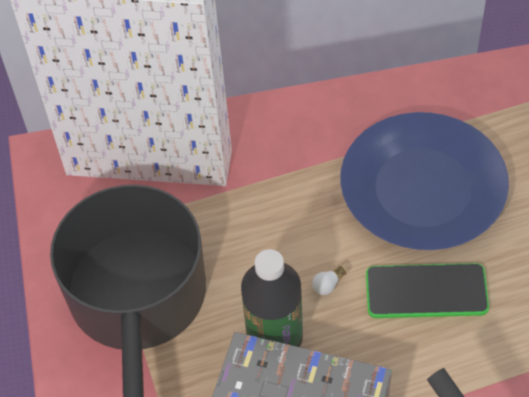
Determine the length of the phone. 0.14m.
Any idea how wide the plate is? 0.21m.
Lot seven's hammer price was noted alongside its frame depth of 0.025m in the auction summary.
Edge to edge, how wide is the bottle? 0.06m.
